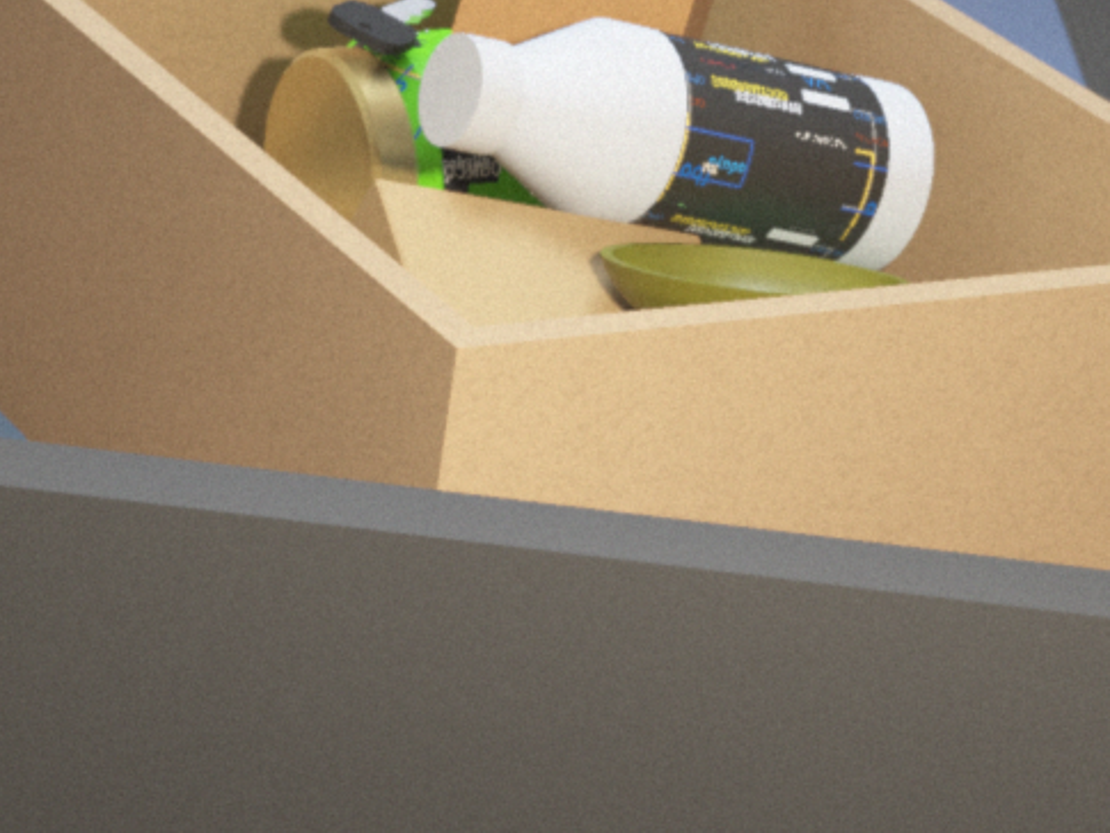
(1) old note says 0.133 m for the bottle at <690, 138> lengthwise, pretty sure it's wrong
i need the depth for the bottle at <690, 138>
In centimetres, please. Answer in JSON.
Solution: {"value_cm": 119.7}
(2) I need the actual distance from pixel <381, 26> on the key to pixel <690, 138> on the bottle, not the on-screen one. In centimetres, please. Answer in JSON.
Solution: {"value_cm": 14.4}
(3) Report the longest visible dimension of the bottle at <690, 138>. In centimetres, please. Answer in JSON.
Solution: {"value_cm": 14.7}
